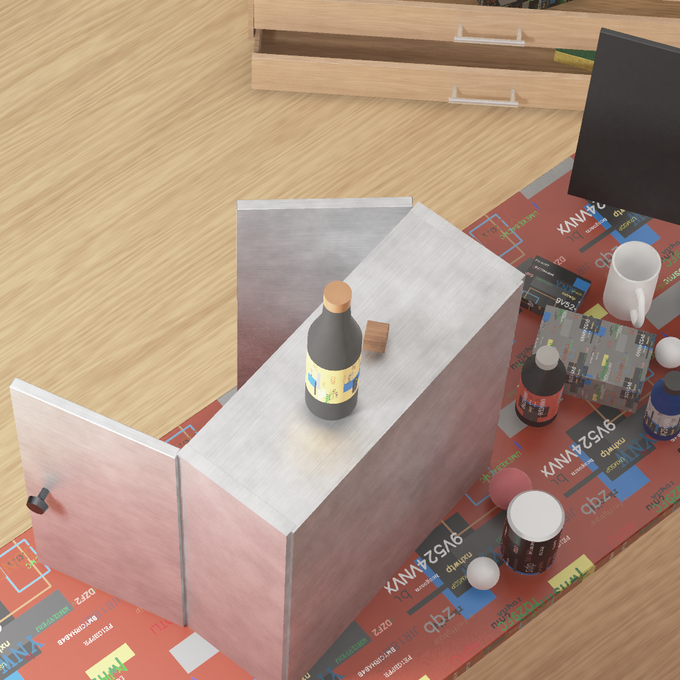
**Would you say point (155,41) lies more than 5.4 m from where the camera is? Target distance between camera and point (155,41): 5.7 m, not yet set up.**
no

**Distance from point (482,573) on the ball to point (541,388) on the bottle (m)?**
0.26 m

